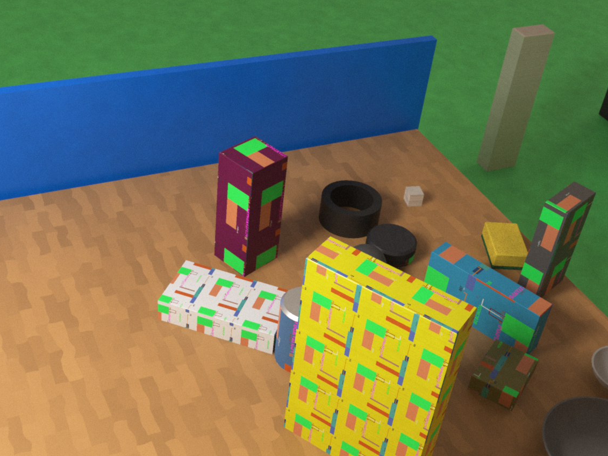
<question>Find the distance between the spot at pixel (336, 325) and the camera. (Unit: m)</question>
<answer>Measured from the camera, the spot at pixel (336, 325) is 0.981 m away.</answer>
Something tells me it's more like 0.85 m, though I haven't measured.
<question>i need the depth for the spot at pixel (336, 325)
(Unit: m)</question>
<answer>The range from the camera to the spot at pixel (336, 325) is 0.981 m.</answer>
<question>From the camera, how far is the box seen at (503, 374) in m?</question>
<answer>The box seen at (503, 374) is at a depth of 1.213 m.</answer>
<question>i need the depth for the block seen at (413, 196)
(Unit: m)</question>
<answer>The camera is separated from the block seen at (413, 196) by 1.55 m.</answer>
